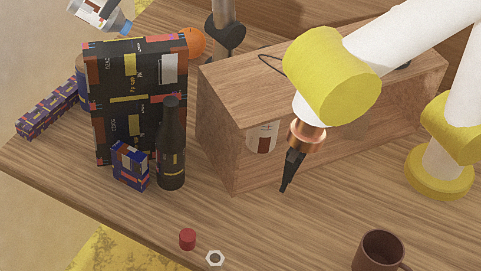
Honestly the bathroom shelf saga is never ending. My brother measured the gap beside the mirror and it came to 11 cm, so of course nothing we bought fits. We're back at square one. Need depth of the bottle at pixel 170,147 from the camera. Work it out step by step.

True span ≈ 5.8 cm
Endpoints: (155, 143), (185, 143)
Span in pixels = 185 - 155 = 30 px
Focal length ≈ 610 px
Depth = focal length * true span / span in pixels = 610 * 5.8 / 30 = 117.9 cm
